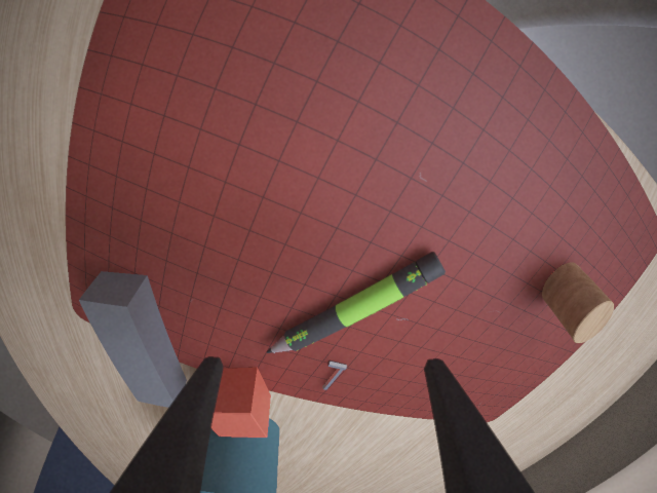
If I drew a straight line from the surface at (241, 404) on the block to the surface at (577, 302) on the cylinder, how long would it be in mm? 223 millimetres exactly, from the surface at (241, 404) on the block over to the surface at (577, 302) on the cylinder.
223

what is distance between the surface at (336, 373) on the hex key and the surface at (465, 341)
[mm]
96

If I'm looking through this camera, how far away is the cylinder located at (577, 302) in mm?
146

